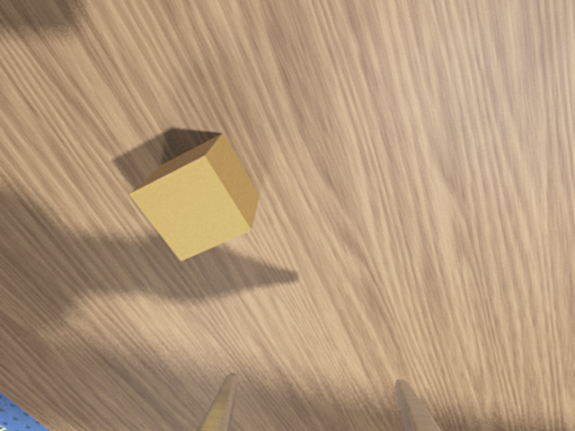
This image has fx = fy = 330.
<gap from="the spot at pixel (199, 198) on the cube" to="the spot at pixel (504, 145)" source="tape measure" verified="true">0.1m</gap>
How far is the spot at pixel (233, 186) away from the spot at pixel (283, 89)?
0.035m
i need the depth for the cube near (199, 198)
0.094m
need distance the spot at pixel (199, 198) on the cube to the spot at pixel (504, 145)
0.1m
